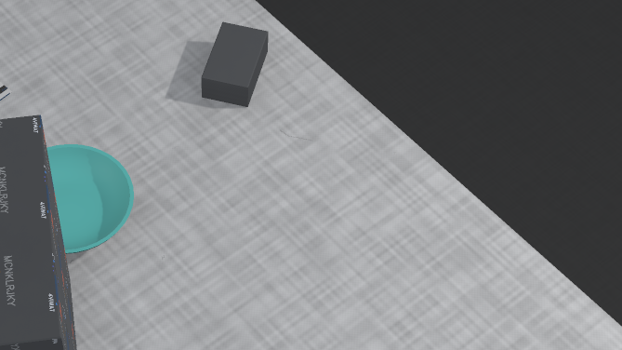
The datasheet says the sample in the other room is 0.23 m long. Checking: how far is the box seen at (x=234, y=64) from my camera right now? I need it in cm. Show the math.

True span ≈ 6.6 cm
Edges: (221, 101), (247, 27)
Apparent span = √((247 − 221)² + (101 − 27)²) = 78 px
Focal length ≈ 1420 px
Distance from the camera = focal length × true span ÷ apparent span = 1420 × 6.6 ÷ 78 = 120.2 cm
